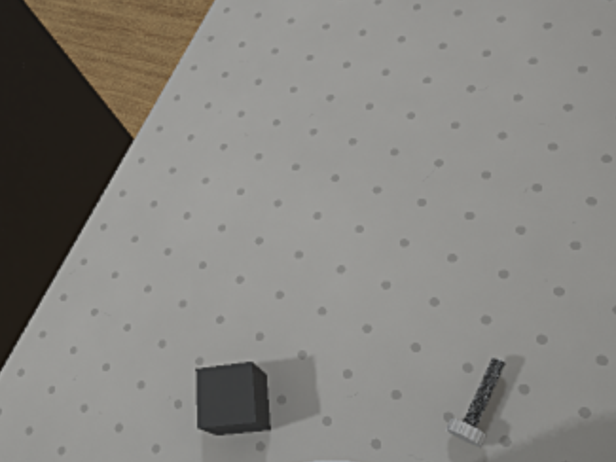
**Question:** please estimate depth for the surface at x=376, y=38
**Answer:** 342mm

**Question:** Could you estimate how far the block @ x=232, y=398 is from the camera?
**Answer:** 244mm

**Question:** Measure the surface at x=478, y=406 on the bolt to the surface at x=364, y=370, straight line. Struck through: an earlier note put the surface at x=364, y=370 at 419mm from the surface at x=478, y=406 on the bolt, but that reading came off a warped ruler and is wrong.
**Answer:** 48mm

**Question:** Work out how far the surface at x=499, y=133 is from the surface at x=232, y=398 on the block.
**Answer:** 178mm

